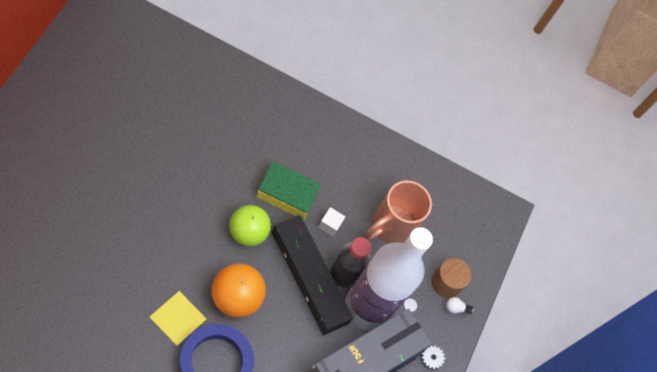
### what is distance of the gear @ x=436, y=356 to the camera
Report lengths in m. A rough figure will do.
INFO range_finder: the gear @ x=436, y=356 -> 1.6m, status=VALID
1.6m.

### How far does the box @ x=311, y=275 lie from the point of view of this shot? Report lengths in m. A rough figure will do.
1.6m.

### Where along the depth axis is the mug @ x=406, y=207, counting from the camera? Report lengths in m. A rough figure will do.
1.7m.

